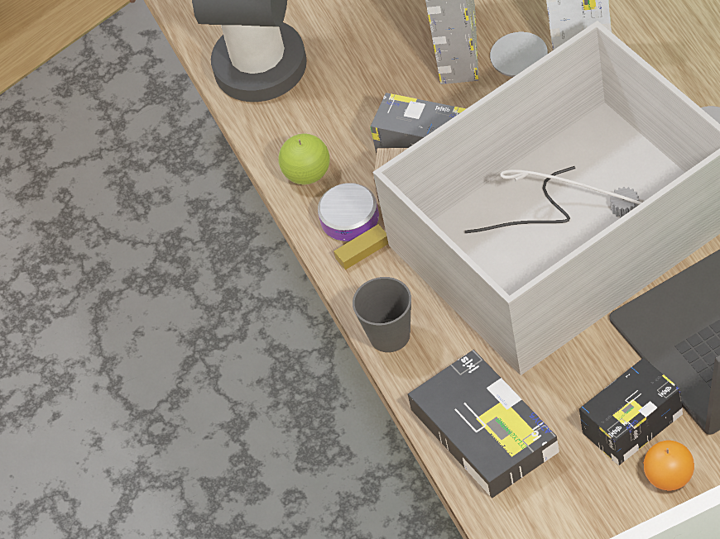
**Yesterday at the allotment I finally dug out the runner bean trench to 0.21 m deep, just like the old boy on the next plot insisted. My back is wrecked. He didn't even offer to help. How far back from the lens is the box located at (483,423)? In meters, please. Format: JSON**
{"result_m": 3.63}

